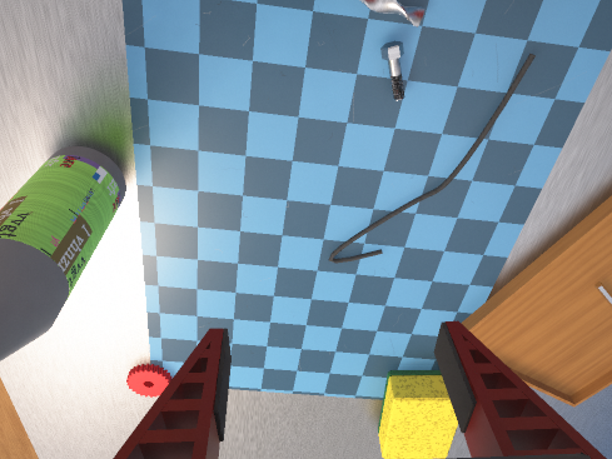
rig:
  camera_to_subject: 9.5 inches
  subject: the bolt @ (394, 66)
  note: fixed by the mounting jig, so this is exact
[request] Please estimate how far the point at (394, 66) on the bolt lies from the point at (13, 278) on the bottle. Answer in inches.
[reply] 8
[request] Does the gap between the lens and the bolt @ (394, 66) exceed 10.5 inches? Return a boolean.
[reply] False
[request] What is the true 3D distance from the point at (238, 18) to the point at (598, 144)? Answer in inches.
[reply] 8.8
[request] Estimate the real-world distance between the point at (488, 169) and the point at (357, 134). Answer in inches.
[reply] 3.4
